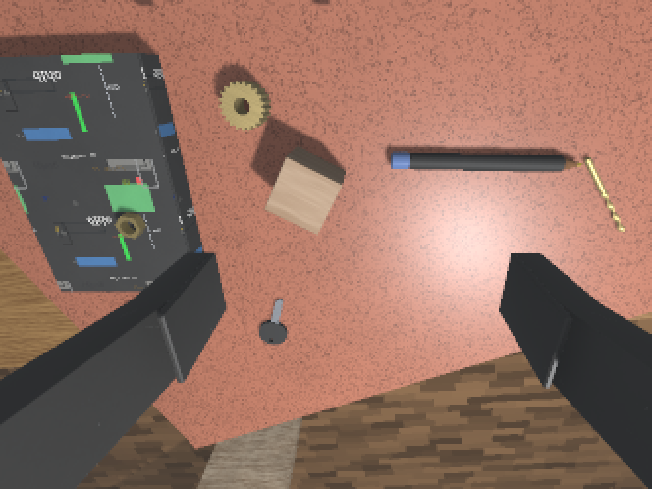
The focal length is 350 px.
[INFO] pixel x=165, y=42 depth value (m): 0.238
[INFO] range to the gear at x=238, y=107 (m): 0.24
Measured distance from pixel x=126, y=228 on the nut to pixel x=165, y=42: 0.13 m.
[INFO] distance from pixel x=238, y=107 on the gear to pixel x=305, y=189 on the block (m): 0.072
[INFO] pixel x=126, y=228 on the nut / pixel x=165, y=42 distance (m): 0.13
